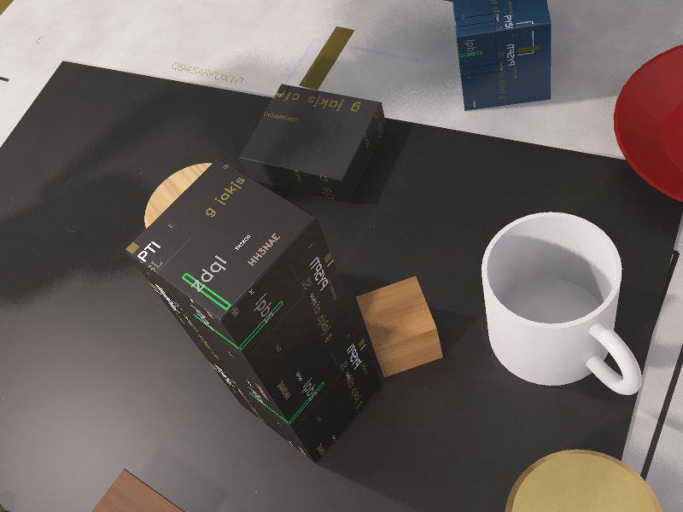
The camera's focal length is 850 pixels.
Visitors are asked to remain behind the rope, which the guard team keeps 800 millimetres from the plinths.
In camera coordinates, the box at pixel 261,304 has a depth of 406 millimetres.
